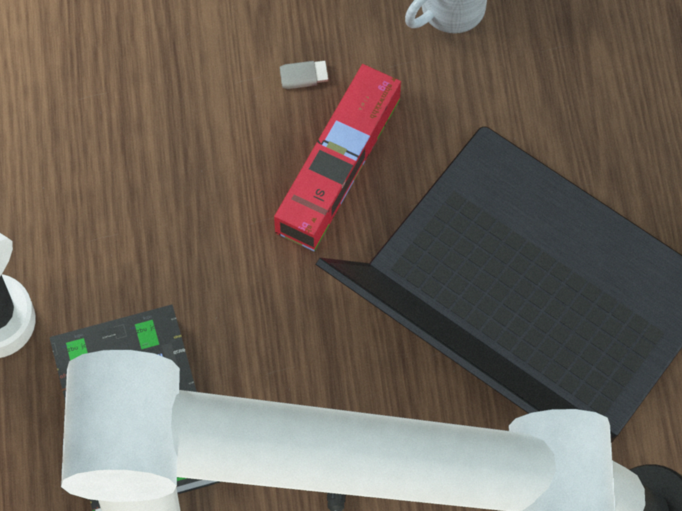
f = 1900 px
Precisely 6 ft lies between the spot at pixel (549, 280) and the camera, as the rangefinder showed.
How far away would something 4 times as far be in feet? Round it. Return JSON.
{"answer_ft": 24}
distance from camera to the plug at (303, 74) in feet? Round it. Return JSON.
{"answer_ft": 6}
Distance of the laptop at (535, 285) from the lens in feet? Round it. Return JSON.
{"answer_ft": 6}
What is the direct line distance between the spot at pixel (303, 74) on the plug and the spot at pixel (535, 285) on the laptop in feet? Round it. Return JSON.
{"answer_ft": 1}
